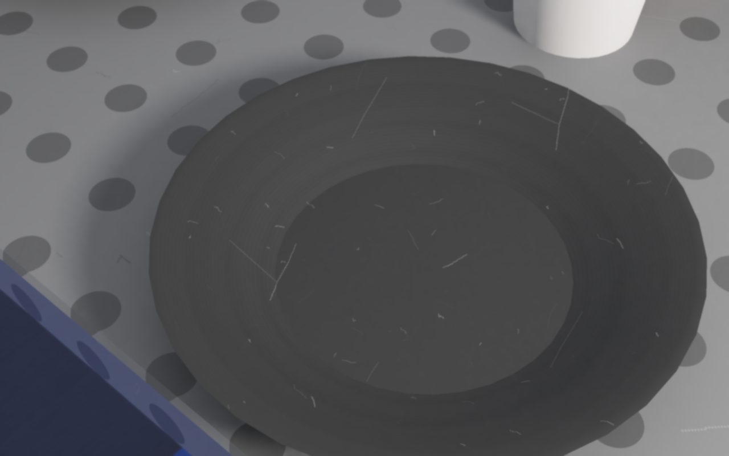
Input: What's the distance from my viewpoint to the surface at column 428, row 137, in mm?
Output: 354
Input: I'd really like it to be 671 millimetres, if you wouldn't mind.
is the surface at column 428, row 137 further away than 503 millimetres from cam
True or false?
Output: false
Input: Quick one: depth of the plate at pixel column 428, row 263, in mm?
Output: 321
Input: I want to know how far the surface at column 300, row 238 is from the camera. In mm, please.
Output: 328
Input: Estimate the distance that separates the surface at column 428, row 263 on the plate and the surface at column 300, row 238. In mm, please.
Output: 42
